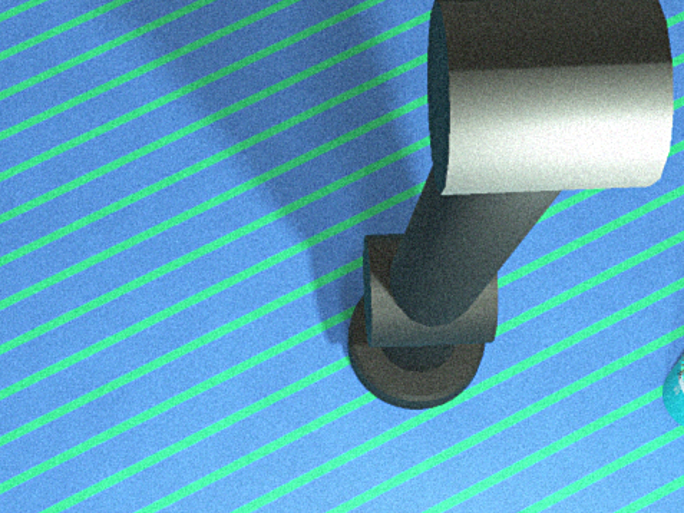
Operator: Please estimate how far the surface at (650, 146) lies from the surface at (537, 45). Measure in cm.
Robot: 7.1
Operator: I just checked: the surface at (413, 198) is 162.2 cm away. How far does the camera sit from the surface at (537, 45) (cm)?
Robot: 78.4
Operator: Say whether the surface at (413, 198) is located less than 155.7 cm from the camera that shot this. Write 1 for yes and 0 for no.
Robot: 0
